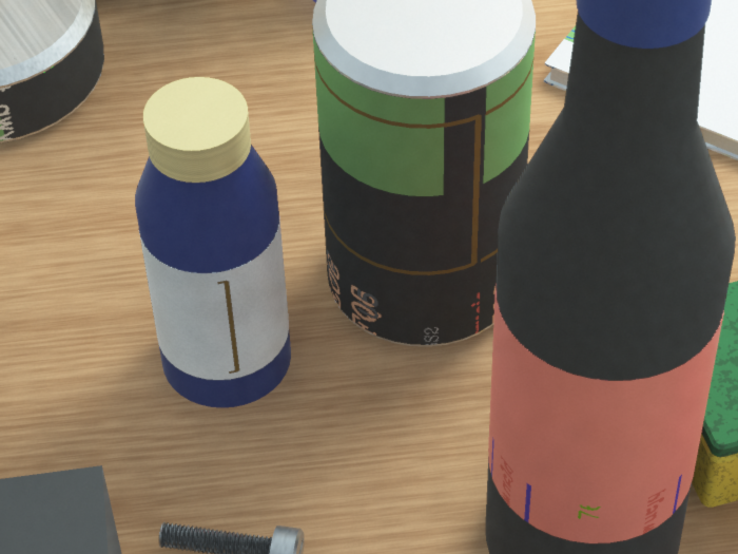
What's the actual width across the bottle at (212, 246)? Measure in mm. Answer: The bottle at (212, 246) measures 42 mm across.
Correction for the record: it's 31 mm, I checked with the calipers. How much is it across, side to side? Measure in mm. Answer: The true width of the bottle at (212, 246) is 31 mm.
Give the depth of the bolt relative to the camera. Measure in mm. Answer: The camera is separated from the bolt by 427 mm.
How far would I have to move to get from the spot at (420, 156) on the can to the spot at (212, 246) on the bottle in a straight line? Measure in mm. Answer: The spot at (420, 156) on the can and the spot at (212, 246) on the bottle are 49 mm apart.
